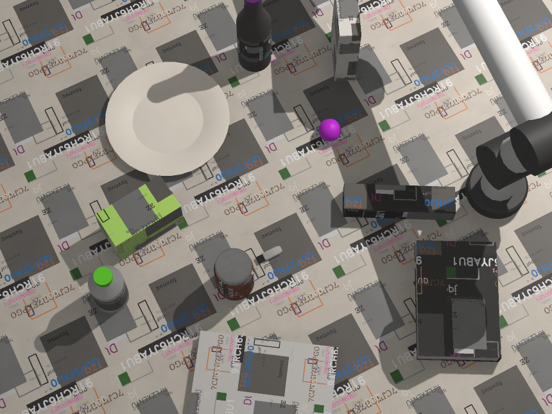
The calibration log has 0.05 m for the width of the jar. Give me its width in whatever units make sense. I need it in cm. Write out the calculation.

True size ≈ 5.0 cm (as stated)
No estimate is needed, so the answer is 5.0 cm.
